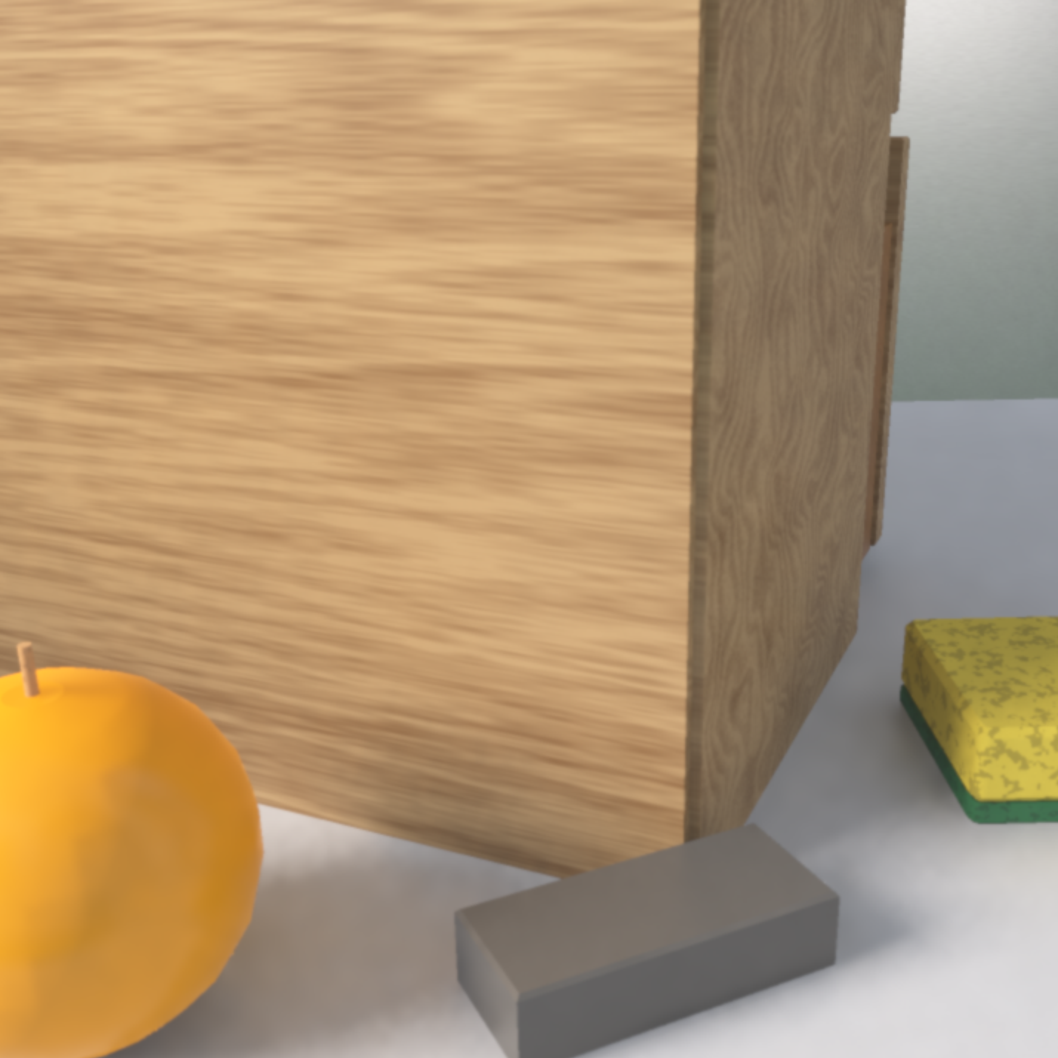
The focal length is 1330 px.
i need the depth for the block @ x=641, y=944 26.1 centimetres
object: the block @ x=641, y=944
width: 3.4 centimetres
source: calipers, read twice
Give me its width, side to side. 3.4 centimetres
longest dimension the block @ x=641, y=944 7.5 centimetres
